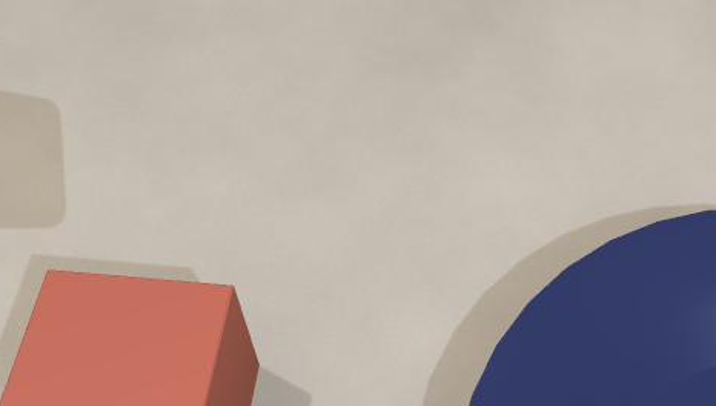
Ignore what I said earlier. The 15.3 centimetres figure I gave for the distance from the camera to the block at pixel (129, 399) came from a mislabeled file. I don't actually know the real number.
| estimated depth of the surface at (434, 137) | 27.3 centimetres |
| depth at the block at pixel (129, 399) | 19.1 centimetres |
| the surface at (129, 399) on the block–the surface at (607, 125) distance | 15.2 centimetres |
